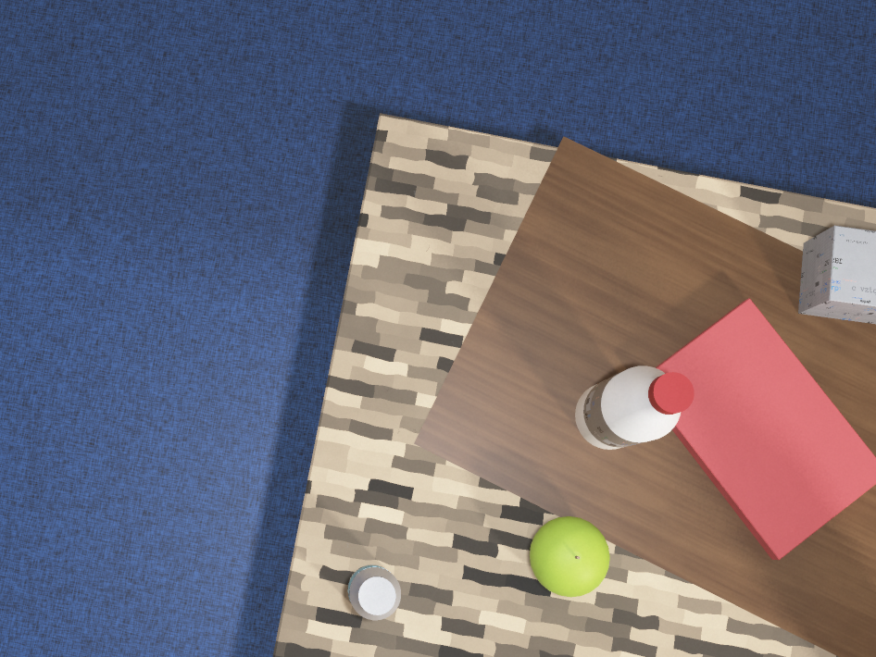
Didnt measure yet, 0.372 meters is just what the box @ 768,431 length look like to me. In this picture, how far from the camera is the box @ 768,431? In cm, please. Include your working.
Physical size ~ 19.5 cm
Edges: (692, 340), (832, 519)
Size in the image = sqrt((832 - 692)**2 + (519 - 340)**2) = 227 px
Focal length ~ 1380 px
Distance = focal length * physical size / size in the image = 1380 * 19.5 / 227 = 118.5 cm
